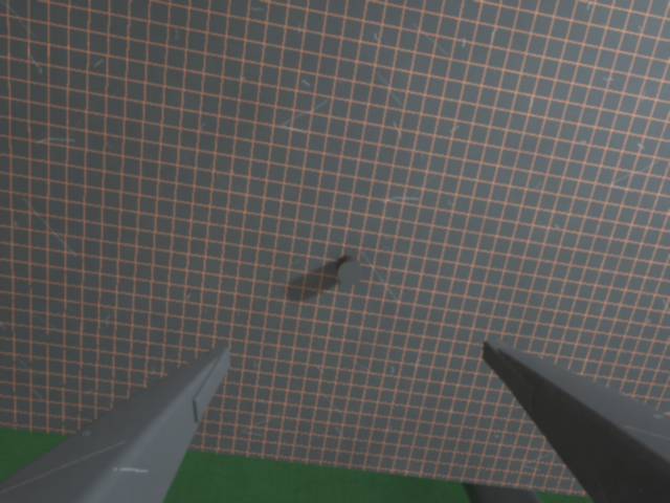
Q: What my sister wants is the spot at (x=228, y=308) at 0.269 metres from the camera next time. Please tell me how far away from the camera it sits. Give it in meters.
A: 0.258 metres
